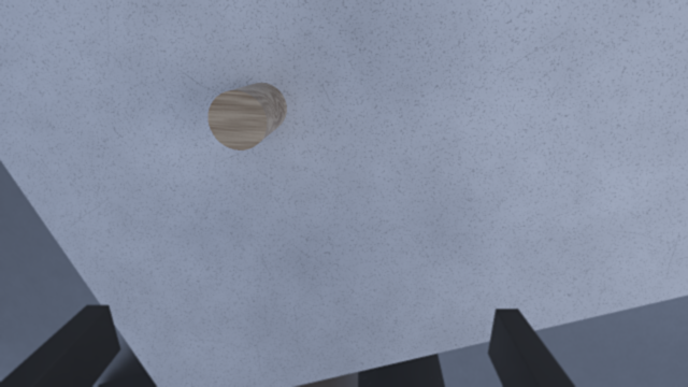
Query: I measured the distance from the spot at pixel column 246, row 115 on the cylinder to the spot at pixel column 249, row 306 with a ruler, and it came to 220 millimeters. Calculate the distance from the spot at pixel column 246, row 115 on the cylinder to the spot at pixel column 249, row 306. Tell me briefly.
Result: Straight line: 220 millimeters.
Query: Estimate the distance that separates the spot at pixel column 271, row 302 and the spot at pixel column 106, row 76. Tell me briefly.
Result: 253 millimeters
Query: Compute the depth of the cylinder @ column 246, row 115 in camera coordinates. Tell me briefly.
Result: Depth: 250 millimeters.
